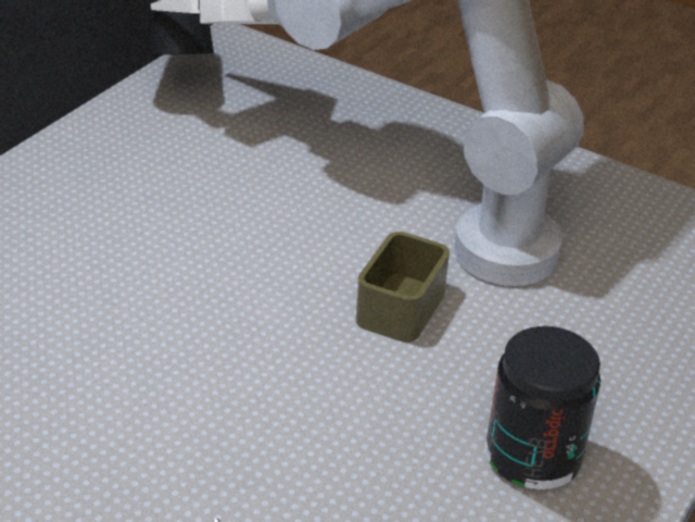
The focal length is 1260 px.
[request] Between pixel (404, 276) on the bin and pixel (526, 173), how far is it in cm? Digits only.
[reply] 17.7
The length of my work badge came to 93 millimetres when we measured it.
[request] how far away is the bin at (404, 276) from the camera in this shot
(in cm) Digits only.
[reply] 129.8
